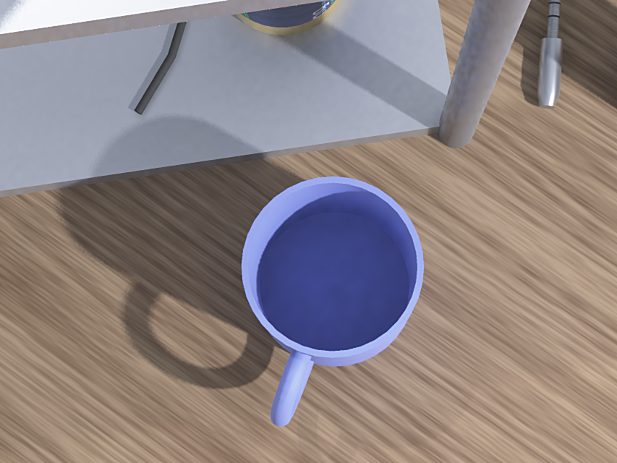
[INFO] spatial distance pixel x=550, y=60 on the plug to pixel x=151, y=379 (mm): 274
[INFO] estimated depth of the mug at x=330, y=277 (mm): 753
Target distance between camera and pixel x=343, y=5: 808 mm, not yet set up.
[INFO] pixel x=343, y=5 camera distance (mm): 760
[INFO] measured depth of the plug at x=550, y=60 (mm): 758
